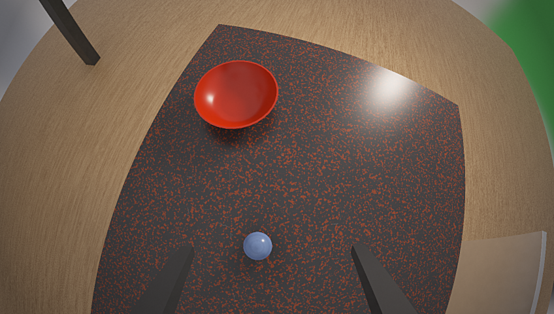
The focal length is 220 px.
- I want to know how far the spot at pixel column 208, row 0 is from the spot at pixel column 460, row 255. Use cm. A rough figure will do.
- About 292 centimeters
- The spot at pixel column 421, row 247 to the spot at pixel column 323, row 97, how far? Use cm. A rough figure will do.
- About 36 centimeters
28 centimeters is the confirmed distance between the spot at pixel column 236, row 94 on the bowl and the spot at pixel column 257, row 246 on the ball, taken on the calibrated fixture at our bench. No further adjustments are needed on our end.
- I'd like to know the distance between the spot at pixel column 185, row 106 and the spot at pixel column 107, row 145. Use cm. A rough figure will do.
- About 121 centimeters
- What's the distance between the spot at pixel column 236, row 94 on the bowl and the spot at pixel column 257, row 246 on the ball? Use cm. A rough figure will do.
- 28 centimeters
